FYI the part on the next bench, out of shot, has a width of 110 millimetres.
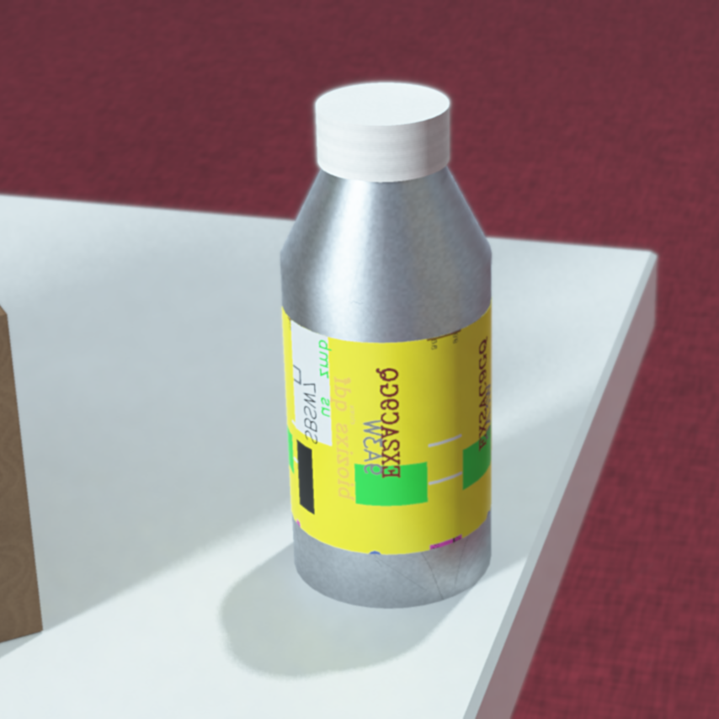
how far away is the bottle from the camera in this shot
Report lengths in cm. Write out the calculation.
True span ≈ 4.8 cm
Edges: (283, 347), (491, 343)
Span in pixels = √((491 − 283)² + (347 − 343)²) = 208 px
Focal length ≈ 2000 px
Distance = focal length × true span / span in pixels = 2000 × 4.8 / 208 = 46.2 cm
